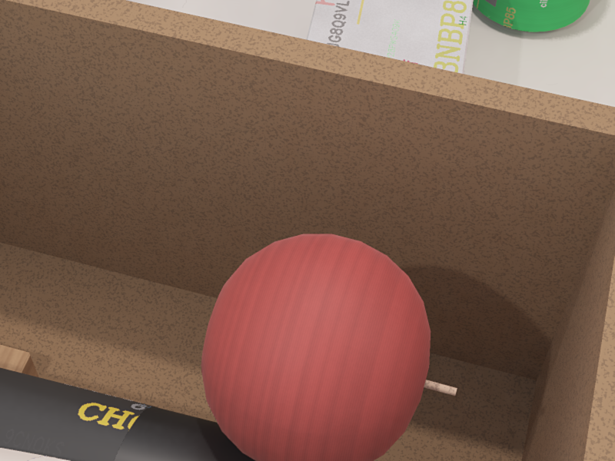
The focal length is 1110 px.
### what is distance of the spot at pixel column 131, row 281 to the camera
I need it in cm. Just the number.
52.5

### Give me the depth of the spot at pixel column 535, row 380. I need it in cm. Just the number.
49.8

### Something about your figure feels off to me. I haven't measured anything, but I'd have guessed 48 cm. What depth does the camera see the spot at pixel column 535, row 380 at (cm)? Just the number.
49.8

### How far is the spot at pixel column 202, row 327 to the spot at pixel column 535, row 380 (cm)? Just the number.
15.3

